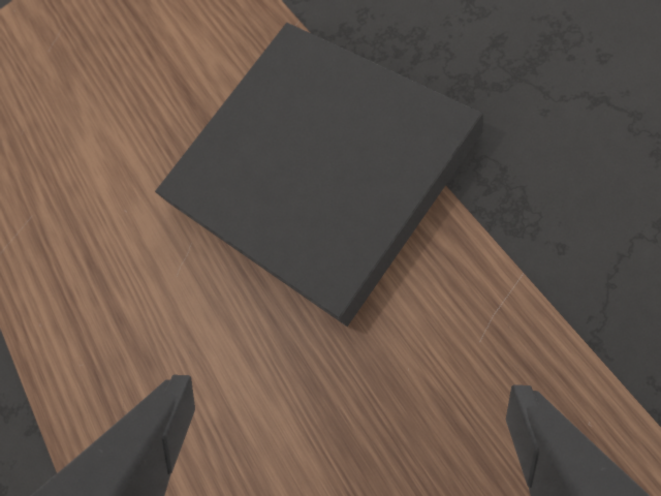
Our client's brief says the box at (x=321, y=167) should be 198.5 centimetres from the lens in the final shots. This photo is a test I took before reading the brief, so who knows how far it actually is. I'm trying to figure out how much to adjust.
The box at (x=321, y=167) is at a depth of 31.7 centimetres.
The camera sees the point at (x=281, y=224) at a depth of 31.2 centimetres.
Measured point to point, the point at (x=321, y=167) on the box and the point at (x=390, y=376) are 11.8 centimetres apart.
